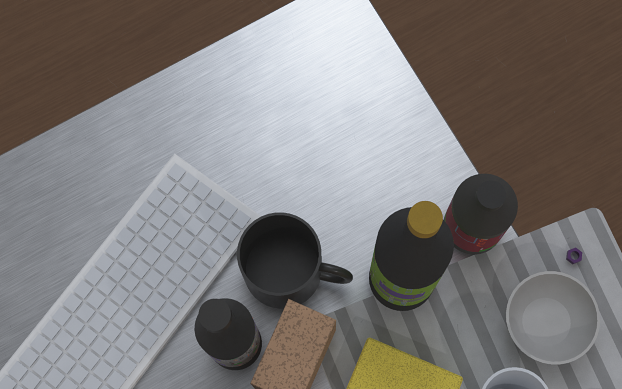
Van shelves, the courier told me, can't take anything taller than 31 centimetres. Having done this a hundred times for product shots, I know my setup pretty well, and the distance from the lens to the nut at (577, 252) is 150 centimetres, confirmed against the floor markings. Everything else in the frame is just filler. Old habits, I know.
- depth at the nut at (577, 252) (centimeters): 150
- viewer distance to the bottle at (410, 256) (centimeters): 123
